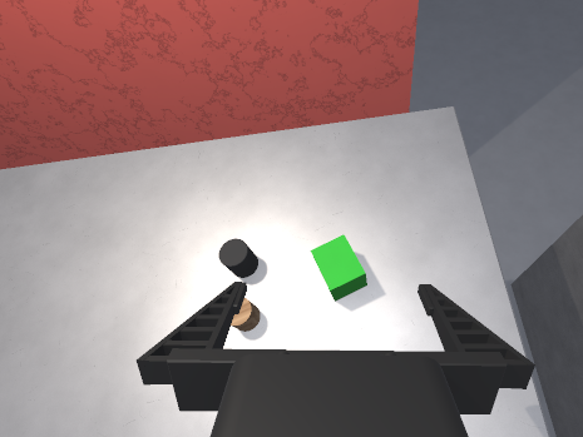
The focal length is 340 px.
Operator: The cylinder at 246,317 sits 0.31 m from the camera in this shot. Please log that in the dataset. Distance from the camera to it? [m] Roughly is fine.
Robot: The camera is 0.31 m from the cylinder at 246,317.
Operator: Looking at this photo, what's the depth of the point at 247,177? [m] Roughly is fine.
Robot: 0.43 m from the camera.
